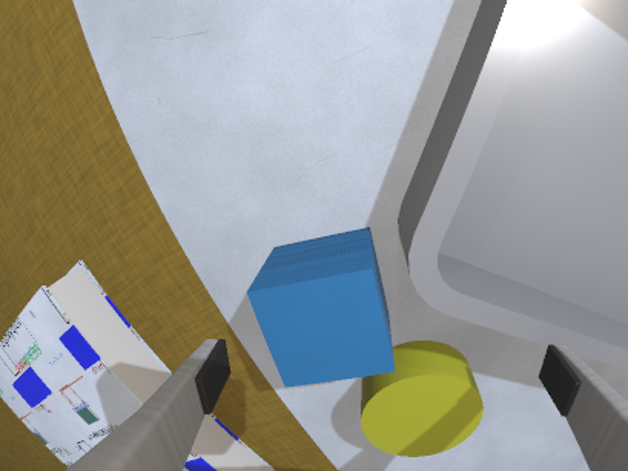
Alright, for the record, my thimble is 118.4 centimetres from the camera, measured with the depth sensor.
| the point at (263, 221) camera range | 13.1 centimetres |
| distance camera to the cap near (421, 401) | 12.3 centimetres |
